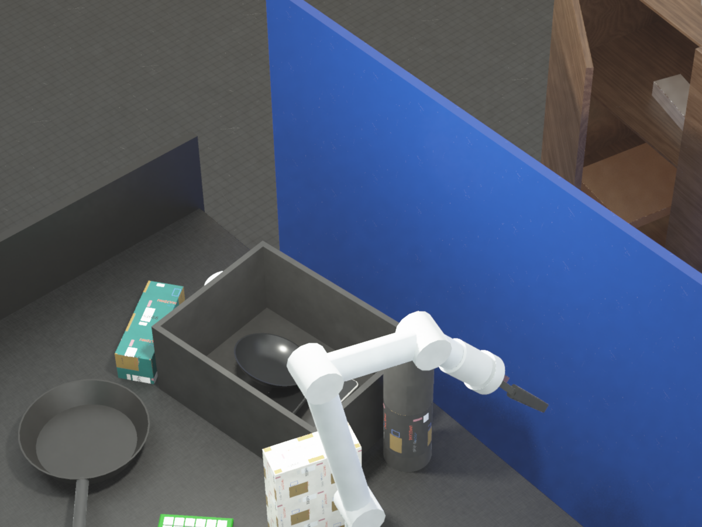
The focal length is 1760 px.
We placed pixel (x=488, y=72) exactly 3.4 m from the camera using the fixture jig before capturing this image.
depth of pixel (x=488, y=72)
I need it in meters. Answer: 3.4 m
